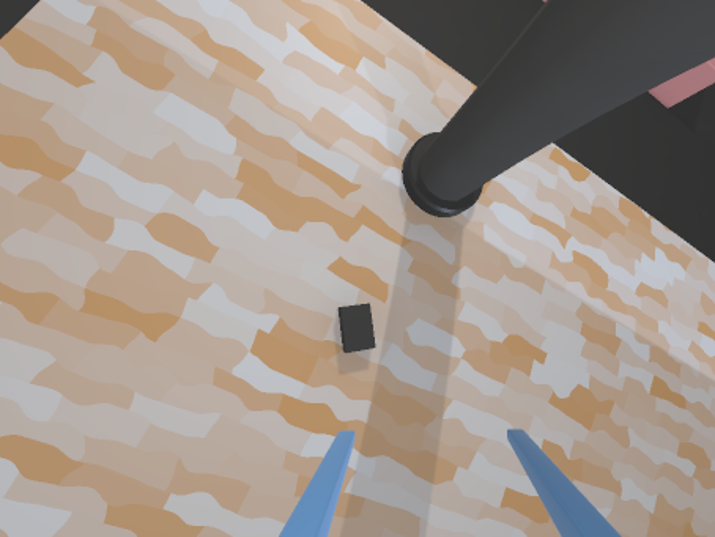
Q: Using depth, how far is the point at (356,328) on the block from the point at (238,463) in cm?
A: Approximately 15 cm
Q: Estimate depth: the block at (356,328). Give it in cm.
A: Approximately 34 cm
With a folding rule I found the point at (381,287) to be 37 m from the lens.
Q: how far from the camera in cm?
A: I think there's been a mix-up: it looks like 37 cm, not 37 m.
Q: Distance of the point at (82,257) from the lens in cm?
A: Approximately 32 cm
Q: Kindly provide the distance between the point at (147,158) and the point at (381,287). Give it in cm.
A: Approximately 23 cm
